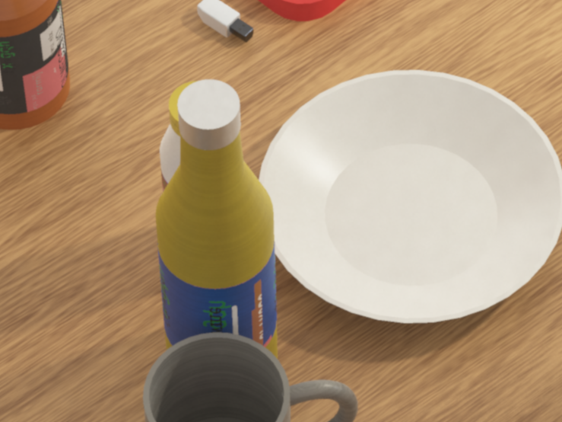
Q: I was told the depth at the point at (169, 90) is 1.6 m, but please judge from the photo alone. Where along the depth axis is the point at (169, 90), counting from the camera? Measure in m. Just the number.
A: 1.81
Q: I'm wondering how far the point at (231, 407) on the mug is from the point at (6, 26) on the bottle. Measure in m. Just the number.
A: 0.24
